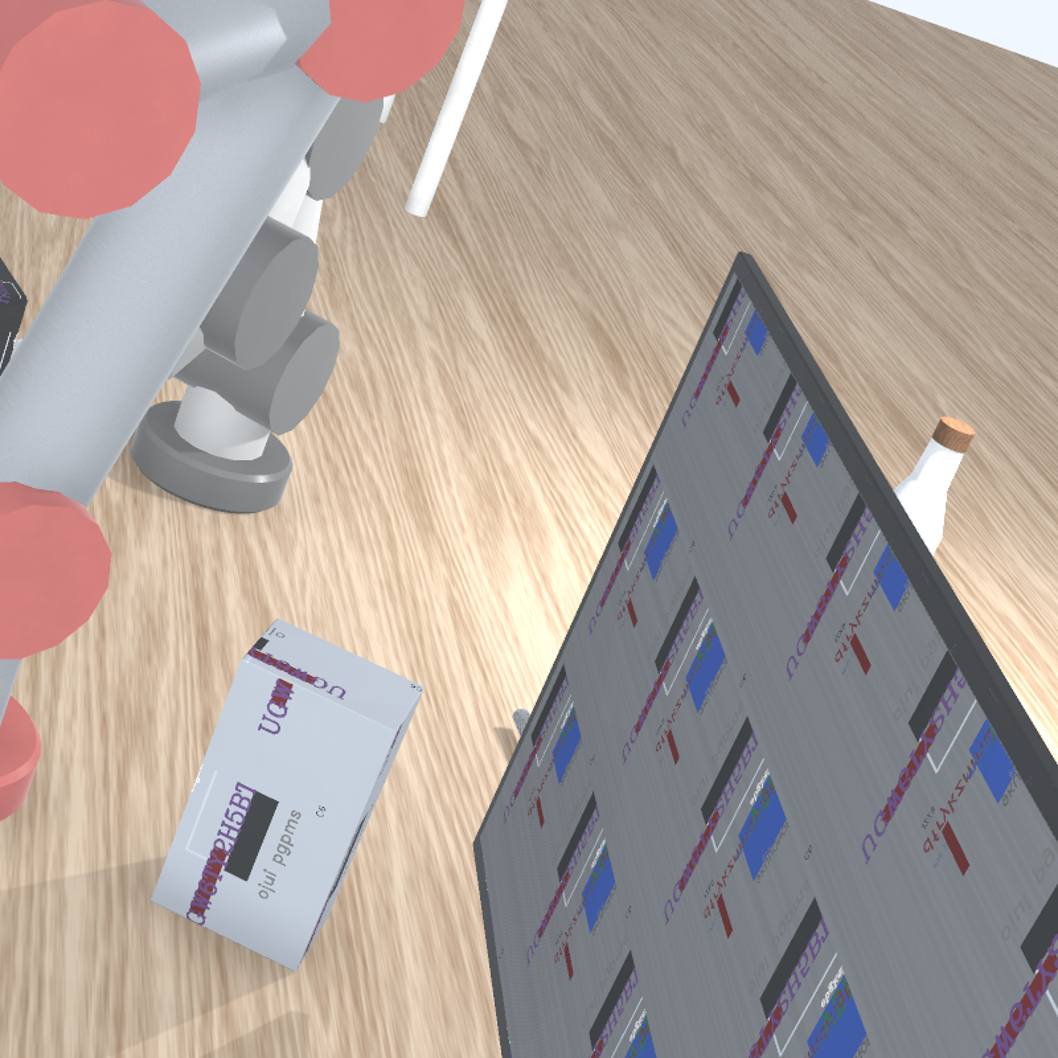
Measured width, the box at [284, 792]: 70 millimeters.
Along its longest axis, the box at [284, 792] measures 131 millimeters.
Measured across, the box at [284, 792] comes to 70 millimeters.
